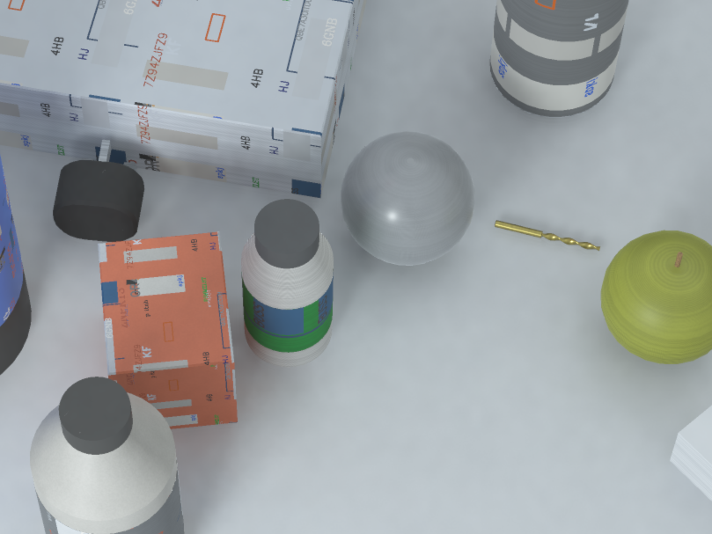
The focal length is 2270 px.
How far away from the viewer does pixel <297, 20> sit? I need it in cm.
115 cm.
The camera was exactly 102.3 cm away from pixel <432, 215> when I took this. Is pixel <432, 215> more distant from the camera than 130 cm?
No.
